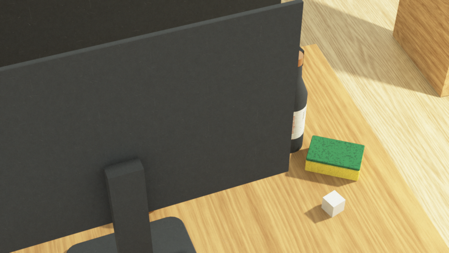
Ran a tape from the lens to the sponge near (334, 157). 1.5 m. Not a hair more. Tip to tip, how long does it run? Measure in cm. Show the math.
Distance = 150.0 cm (from the question)
Endpoints: (307, 152), (361, 163)
Size in the image = √((361 − 307)² + (163 − 152)²) = 55 px
Focal length ≈ 750 px
Real size = distance × size in the image / focal length = 150.0 × 55 / 750 = 11.0 cm
